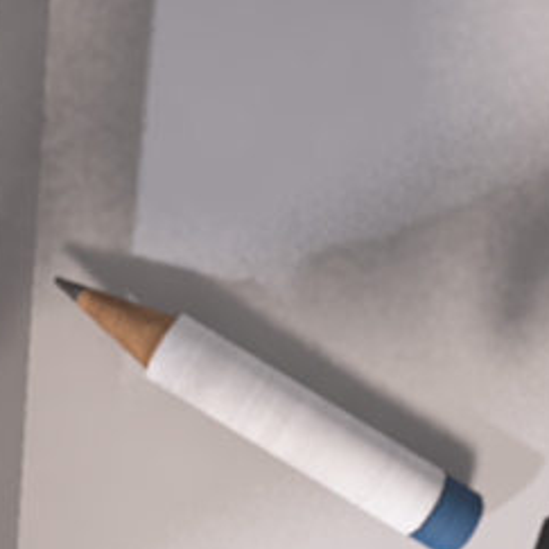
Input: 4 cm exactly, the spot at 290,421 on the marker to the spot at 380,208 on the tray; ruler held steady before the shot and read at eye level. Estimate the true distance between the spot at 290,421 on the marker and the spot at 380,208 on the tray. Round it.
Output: 4 cm
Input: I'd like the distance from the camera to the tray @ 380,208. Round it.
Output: about 13 cm
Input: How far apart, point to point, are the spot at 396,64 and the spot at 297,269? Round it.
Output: about 4 cm
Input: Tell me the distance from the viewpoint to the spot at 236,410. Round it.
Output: about 12 cm
